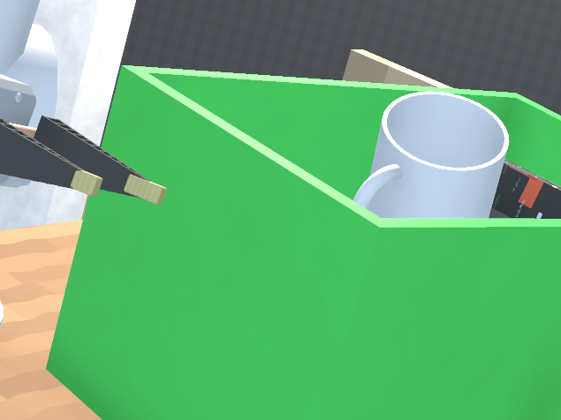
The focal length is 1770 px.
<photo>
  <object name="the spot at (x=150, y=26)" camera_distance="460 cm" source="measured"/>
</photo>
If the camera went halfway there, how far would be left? 230 cm
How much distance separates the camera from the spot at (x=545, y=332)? 110.9 cm
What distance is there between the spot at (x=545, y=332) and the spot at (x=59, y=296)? 41.7 cm
